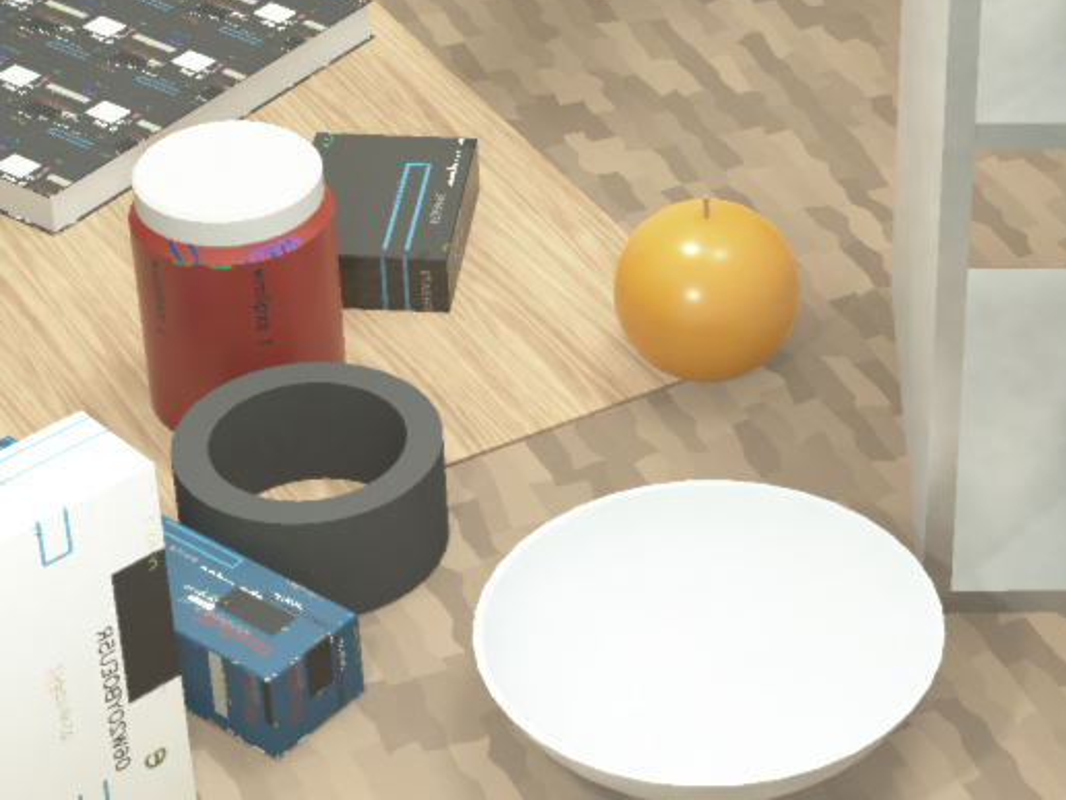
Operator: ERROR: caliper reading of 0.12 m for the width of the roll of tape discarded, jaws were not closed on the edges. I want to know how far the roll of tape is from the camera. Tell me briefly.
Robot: Roughly 1.28 m.
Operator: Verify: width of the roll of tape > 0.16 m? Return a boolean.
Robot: false
